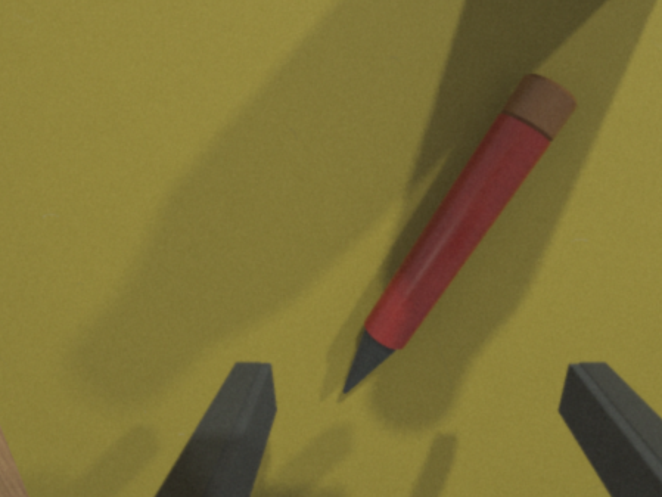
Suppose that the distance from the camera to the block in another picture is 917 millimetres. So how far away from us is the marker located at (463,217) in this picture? 108 millimetres
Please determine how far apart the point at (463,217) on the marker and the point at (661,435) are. 65 millimetres
